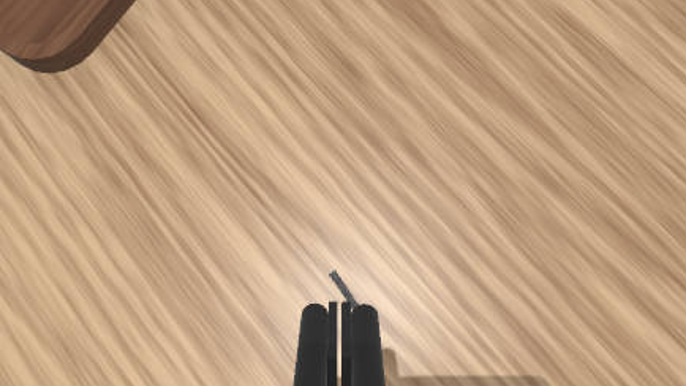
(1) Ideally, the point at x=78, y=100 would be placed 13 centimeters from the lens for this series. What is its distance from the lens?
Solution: approximately 25 centimeters
